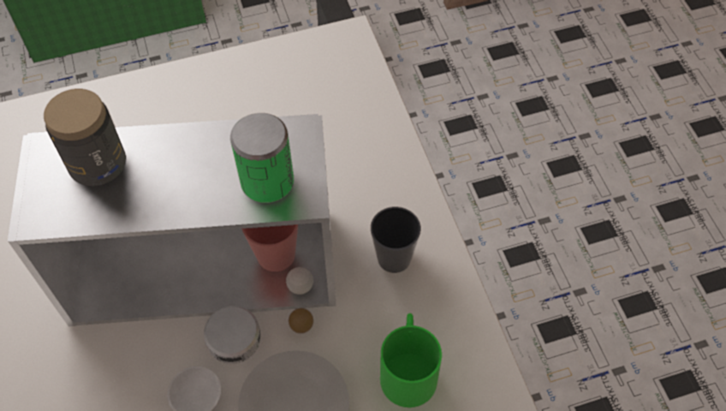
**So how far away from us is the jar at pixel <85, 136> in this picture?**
About 111.5 centimeters from the camera.

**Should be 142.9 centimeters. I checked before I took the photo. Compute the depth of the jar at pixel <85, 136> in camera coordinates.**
Using the given value, 142.9 centimeters.

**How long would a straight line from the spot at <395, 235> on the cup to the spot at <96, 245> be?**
63.4 centimeters

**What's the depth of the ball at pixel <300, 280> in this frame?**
The depth is 176.1 centimeters.

